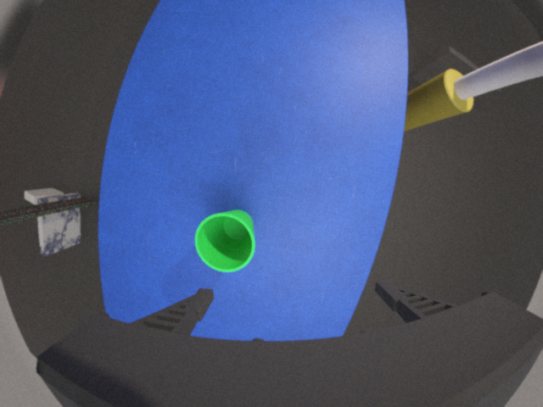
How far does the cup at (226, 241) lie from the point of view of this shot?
301 mm.
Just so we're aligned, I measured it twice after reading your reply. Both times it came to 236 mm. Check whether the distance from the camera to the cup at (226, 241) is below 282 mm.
Yes.
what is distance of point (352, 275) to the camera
257 mm.
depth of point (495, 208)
948 mm.
